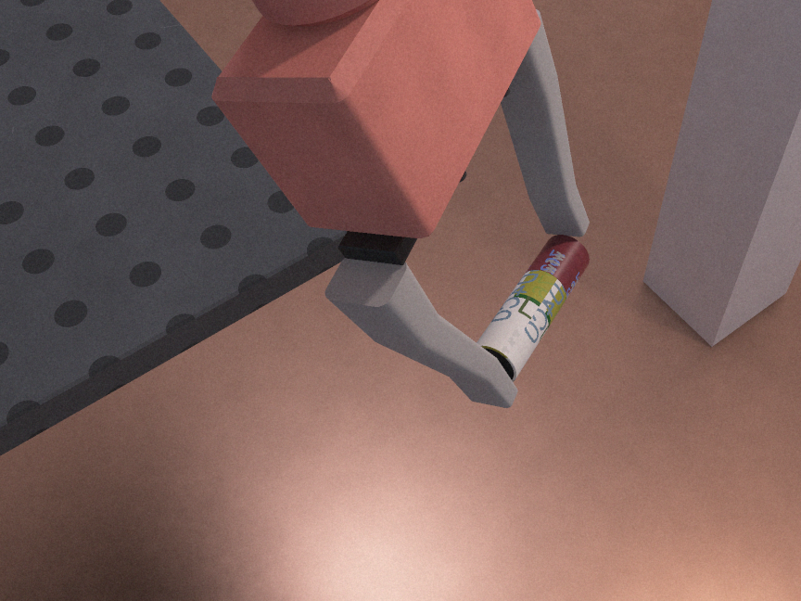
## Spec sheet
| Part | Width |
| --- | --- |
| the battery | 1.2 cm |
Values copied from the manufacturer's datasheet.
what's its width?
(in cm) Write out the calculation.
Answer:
Physical size ≈ 1.2 cm (from the question)
There's nothing to calculate: the width is 1.2 cm.
